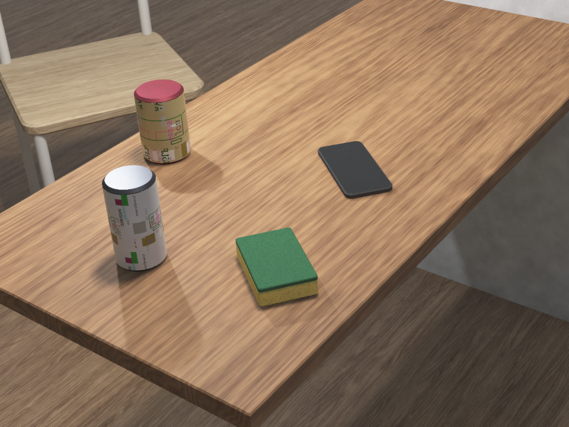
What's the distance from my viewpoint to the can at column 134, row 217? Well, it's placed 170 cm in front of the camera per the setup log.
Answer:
170 cm.
